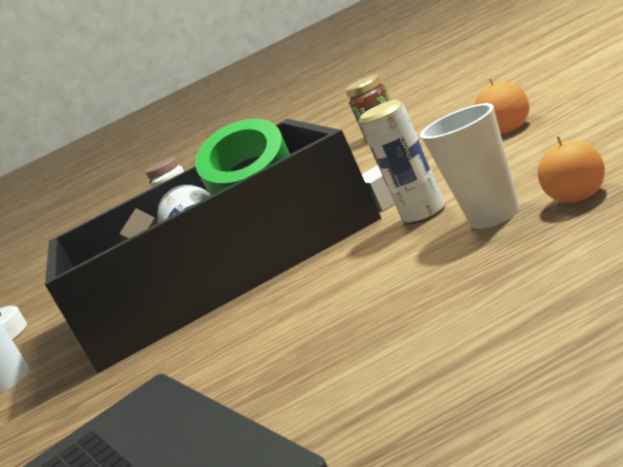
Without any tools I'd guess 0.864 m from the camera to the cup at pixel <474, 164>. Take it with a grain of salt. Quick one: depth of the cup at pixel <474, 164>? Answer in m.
0.827
